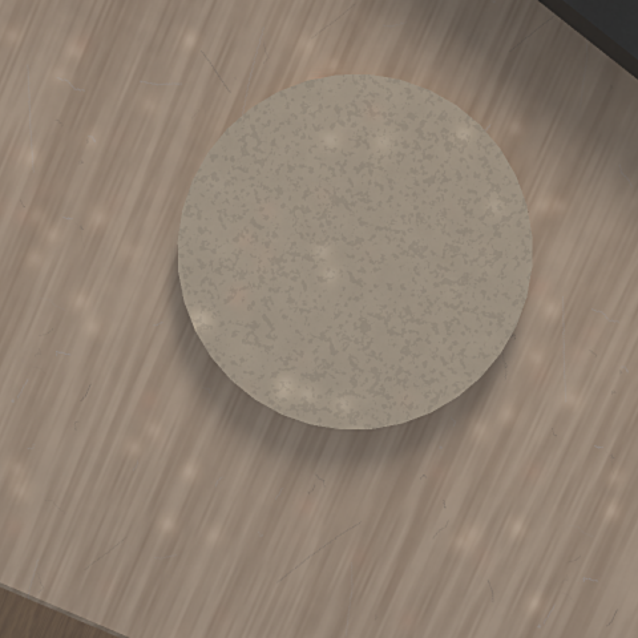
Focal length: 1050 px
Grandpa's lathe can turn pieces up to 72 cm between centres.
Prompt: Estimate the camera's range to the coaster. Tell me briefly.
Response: Close to 28.7 cm.

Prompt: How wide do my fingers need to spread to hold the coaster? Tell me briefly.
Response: roughly 9.6 cm

